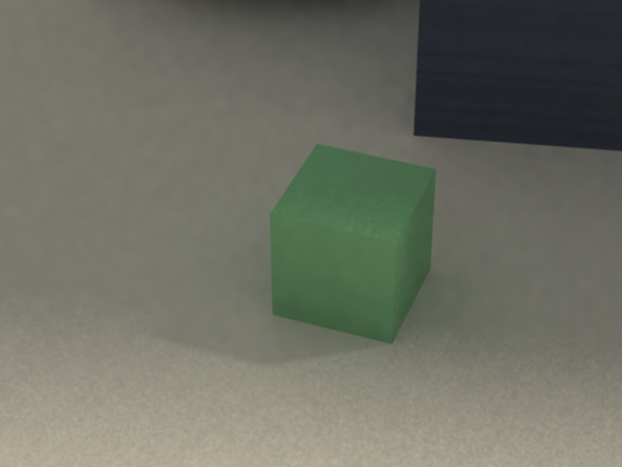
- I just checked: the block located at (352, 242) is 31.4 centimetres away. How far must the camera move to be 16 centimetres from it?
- Going by the figure you gave, it's 15.4 centimetres.
